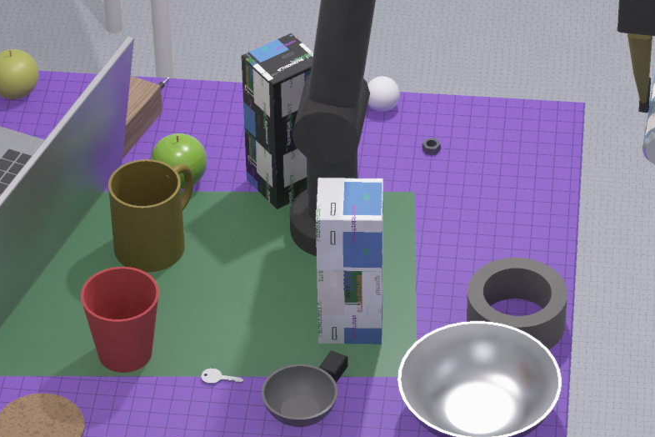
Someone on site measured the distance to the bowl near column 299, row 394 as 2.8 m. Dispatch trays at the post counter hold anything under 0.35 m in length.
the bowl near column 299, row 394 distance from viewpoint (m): 2.8
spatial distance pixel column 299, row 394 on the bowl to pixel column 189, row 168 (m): 0.31
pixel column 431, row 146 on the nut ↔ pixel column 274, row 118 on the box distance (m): 0.24
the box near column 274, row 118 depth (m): 2.92
